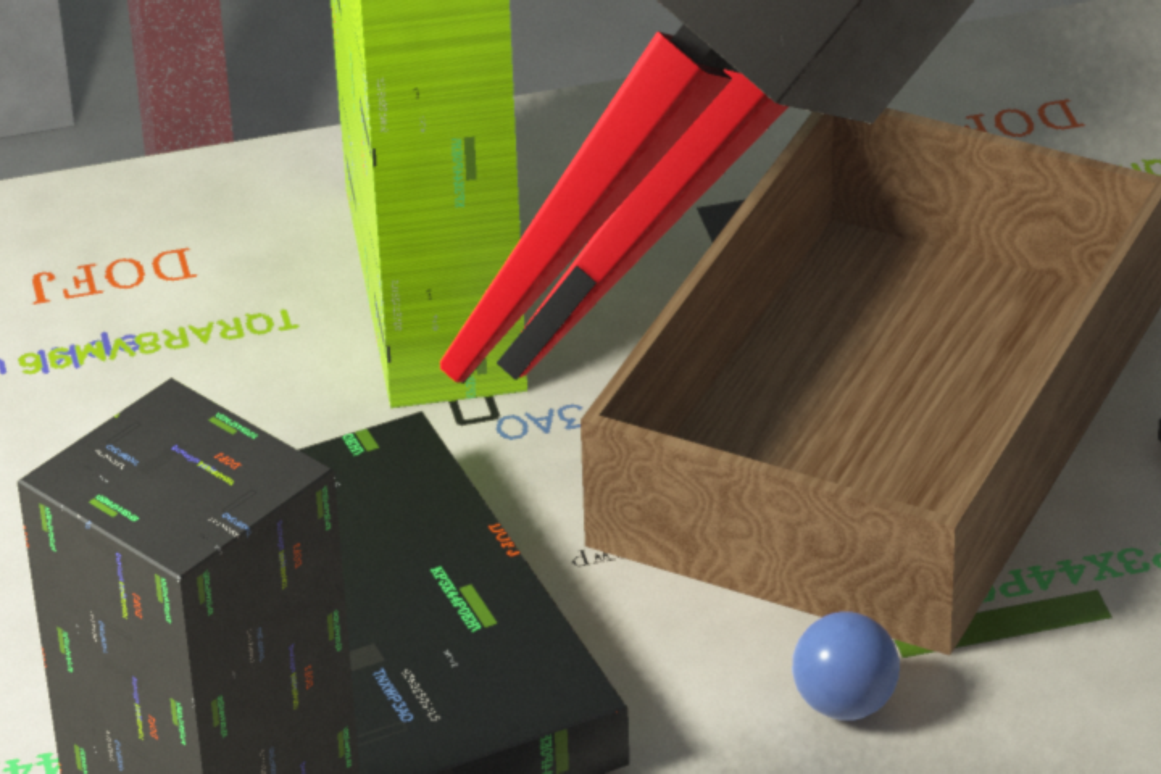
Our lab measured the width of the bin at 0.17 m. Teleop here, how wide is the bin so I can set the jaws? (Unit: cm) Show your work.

Physical size ≈ 17.0 cm, as given
There's nothing to calculate: the width is 17.0 cm.
